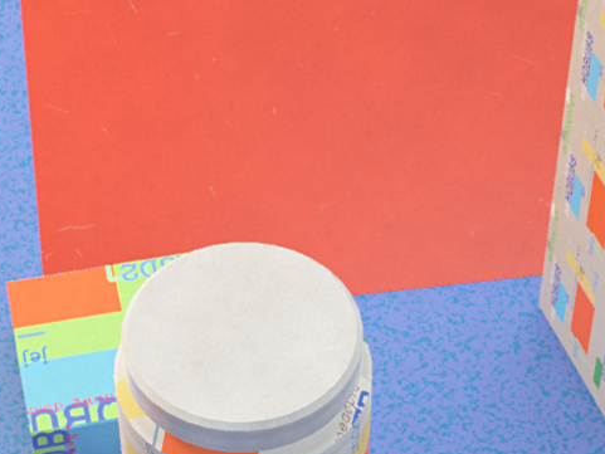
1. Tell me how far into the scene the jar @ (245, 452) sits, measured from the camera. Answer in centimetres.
66.3
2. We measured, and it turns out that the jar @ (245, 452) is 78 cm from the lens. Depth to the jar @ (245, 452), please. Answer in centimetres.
78
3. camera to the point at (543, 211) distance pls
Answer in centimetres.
106.6
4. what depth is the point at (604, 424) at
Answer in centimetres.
97.9
